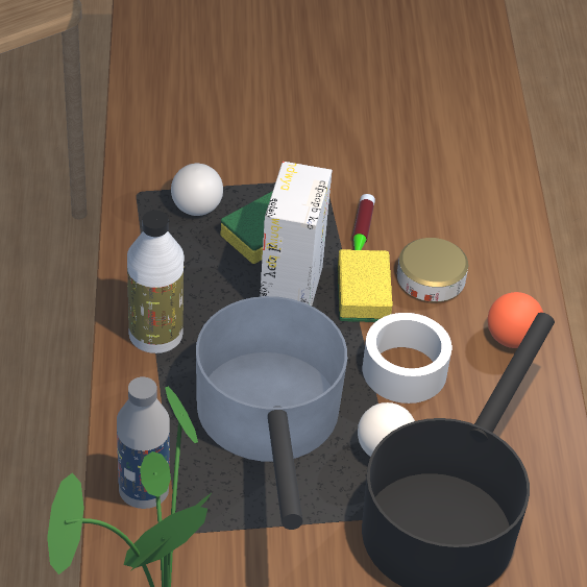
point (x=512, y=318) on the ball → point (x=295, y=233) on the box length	0.28 m
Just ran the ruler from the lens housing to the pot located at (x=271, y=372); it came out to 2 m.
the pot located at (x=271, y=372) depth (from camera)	2 m
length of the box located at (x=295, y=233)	0.16 m
